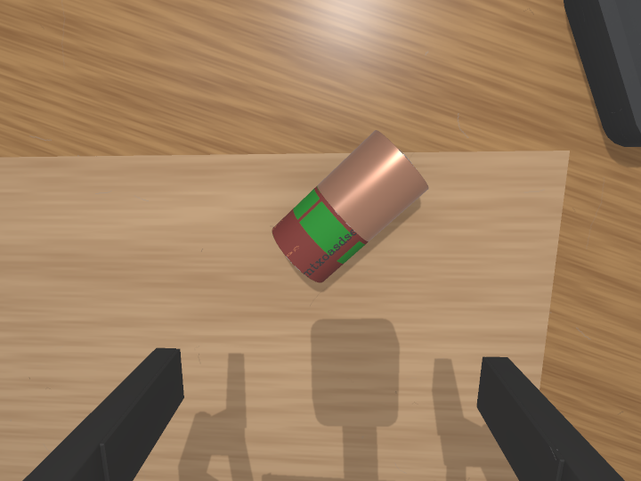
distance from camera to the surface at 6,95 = 177 millimetres
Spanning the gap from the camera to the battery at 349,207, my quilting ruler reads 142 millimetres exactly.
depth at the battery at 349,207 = 142 millimetres
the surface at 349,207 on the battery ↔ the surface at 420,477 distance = 162 millimetres
